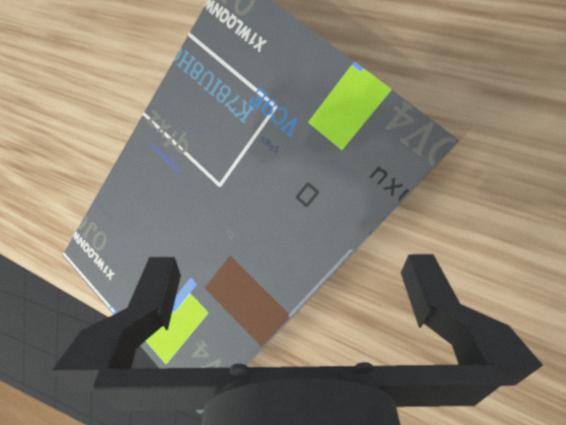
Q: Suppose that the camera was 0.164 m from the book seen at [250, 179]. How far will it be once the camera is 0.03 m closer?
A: 0.134 m
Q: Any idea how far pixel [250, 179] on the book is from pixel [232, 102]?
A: 0.038 m
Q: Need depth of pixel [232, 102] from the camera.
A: 0.163 m
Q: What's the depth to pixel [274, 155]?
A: 0.159 m
